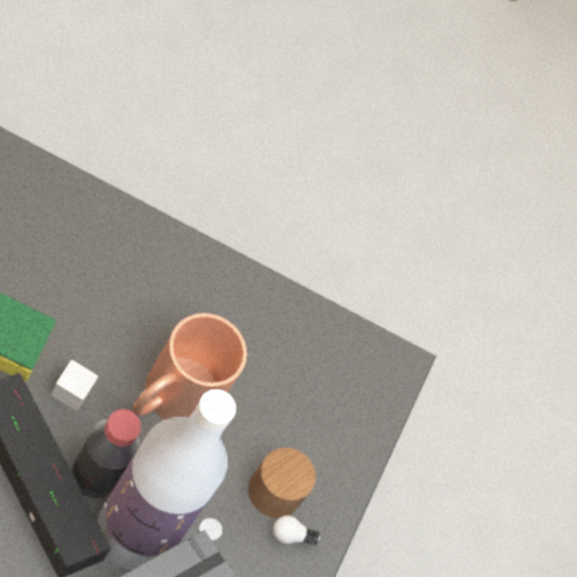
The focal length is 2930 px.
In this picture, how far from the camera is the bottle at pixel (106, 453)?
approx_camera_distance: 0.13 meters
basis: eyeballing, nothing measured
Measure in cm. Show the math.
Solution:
True size ≈ 4.3 cm
Edges: (86, 440), (127, 465)
Size in the image = √((127 − 86)² + (465 − 440)²) = 48 px
Depth = focal length × true size / size in the image = 2930 × 4.3 / 48 = 262.5 cm
